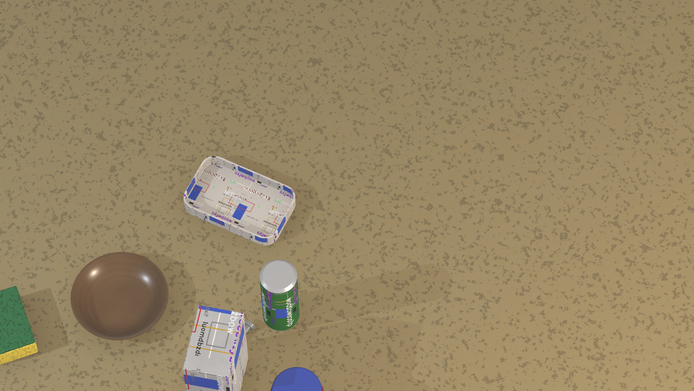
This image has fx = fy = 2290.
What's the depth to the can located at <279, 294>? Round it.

About 322 cm from the camera.

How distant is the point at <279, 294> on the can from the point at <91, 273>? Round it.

Looks like 31 cm.

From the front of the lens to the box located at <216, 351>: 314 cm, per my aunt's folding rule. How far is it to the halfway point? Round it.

That would be 157 cm.

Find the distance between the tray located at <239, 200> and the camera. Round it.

It's 342 cm away.

